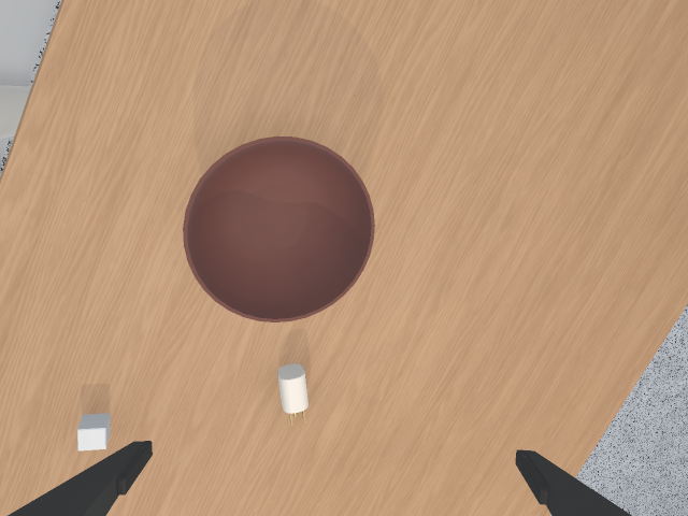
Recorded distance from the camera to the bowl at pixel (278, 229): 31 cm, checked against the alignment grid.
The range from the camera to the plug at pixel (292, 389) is 33.2 cm.
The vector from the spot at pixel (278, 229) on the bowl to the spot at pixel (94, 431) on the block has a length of 17.6 cm.
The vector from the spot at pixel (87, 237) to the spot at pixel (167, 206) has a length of 4.9 cm.
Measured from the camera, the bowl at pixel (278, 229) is 31 cm away.
